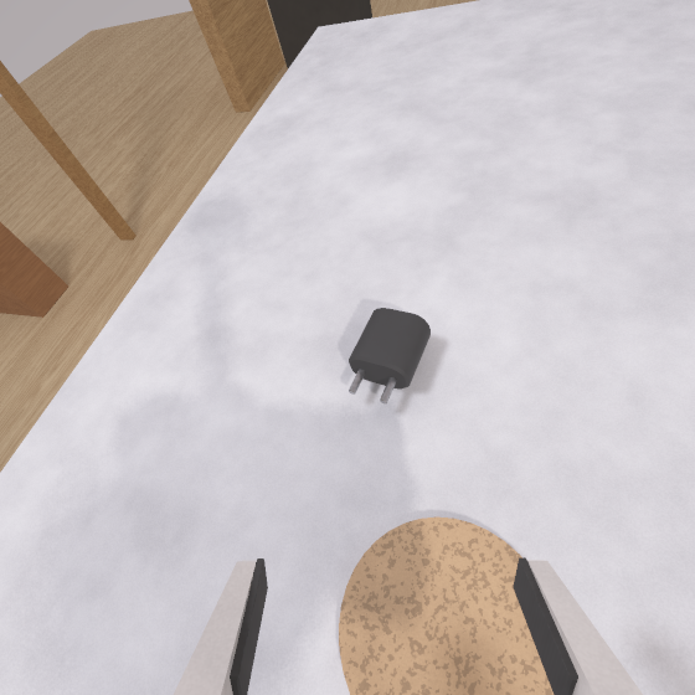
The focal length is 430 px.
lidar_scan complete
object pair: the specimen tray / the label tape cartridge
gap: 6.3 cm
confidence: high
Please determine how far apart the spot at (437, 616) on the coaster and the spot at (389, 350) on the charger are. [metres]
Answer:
About 0.123 metres
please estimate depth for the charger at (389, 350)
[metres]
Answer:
About 0.231 metres
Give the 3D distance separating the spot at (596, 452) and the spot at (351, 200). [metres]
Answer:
About 0.262 metres
